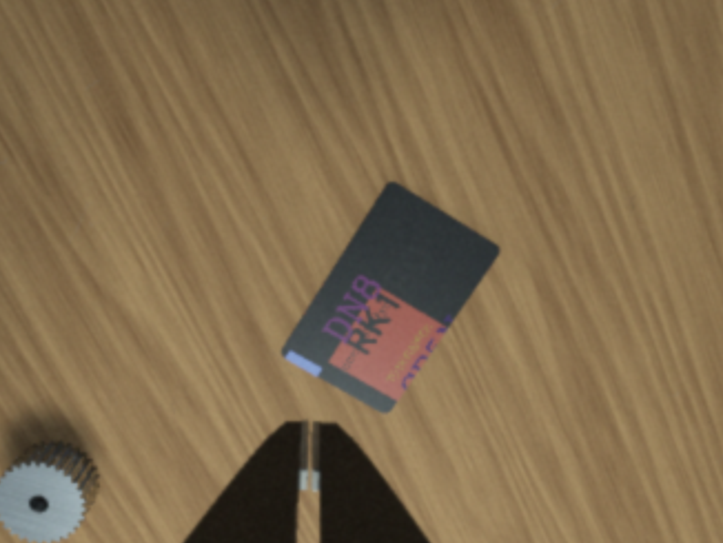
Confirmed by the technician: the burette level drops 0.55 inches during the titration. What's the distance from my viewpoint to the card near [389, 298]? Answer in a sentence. The range from the camera to the card near [389, 298] is 9.5 inches.
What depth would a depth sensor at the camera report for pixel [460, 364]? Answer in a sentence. The distance between the lens and pixel [460, 364] is 9.9 inches.
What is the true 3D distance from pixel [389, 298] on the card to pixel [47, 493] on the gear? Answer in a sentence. Taking depth into account, pixel [389, 298] on the card and pixel [47, 493] on the gear are 6.3 inches apart.
